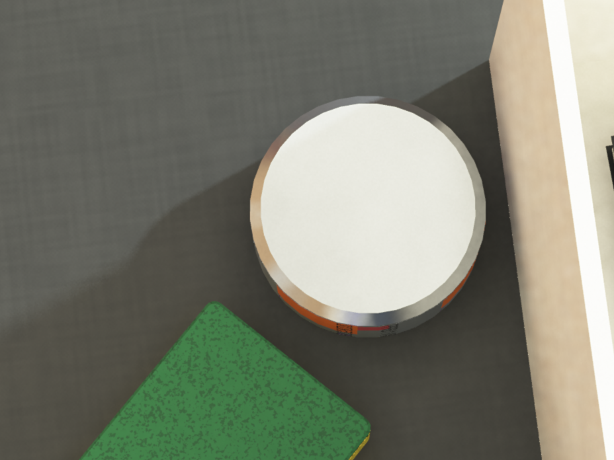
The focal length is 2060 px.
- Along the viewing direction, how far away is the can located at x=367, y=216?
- roughly 0.736m
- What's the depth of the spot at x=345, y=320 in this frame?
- roughly 0.732m
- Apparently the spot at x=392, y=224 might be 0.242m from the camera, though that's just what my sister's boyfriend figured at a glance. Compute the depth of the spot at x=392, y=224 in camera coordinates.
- roughly 0.736m
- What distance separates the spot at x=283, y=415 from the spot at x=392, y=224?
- roughly 0.078m
